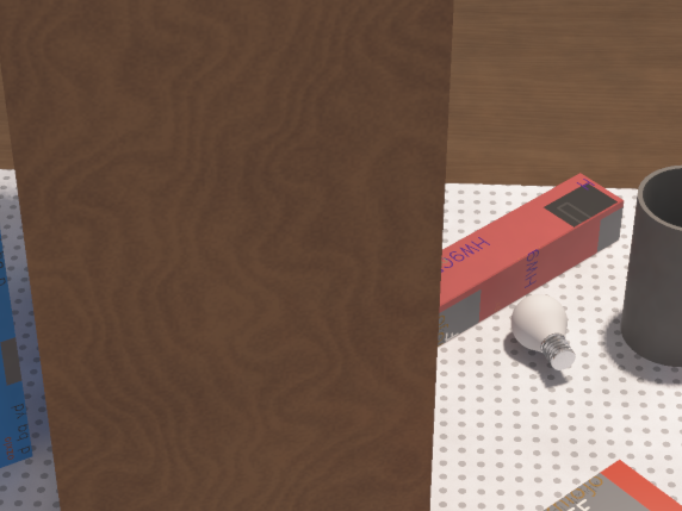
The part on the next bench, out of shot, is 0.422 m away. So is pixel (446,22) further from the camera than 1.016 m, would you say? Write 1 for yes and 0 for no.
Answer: 0
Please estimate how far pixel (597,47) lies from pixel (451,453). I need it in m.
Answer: 1.583
